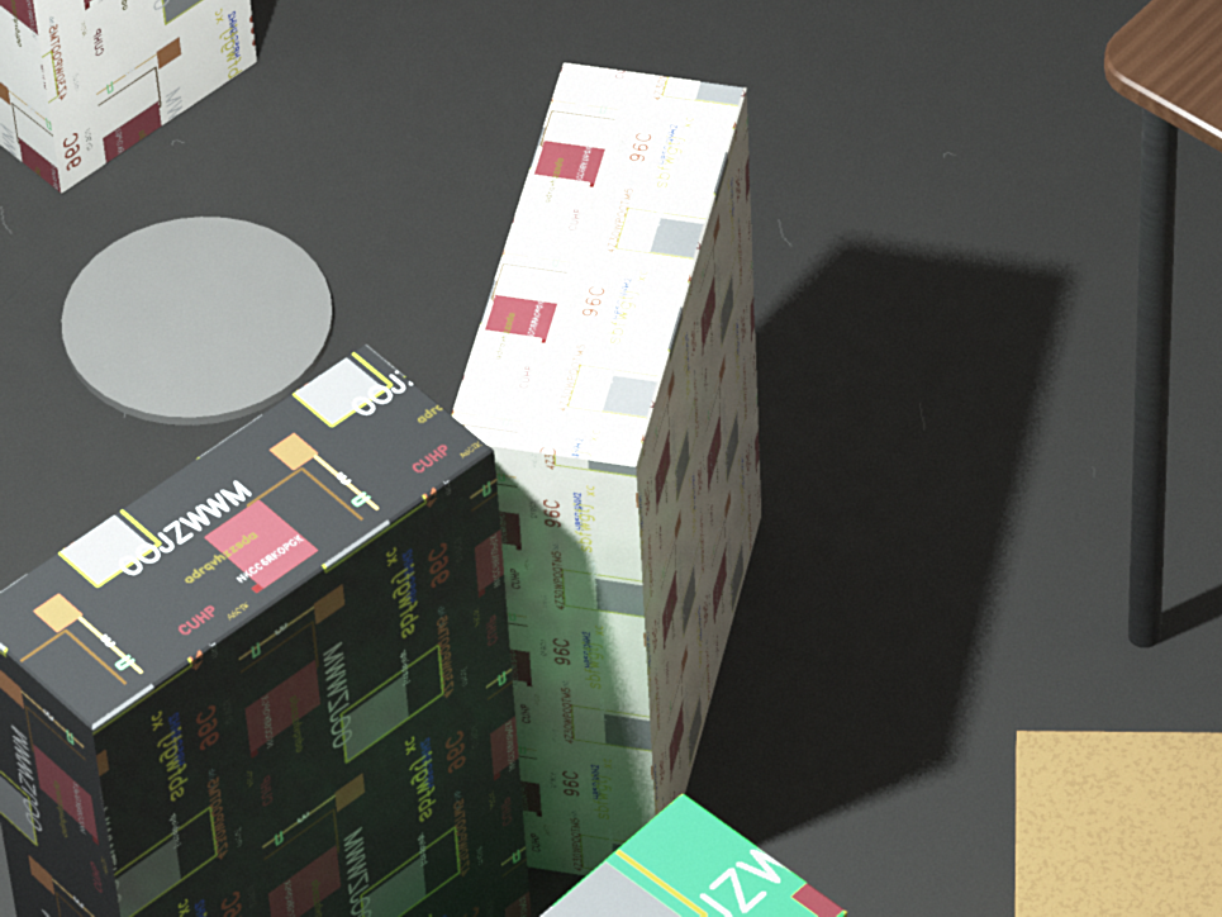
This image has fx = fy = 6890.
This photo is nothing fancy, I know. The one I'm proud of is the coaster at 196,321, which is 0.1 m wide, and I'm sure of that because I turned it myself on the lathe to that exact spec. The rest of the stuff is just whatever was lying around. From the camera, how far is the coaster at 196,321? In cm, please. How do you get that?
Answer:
Physical size = 10.0 cm, as given
Opposite edges: (62, 333), (330, 308)
Size in pixels = sqrt((330 - 62)^2 + (333 - 308)^2) = 269 px
Depth = focal length * physical size / size in pixels = 6890 * 10.0 / 269 = 256.1 cm
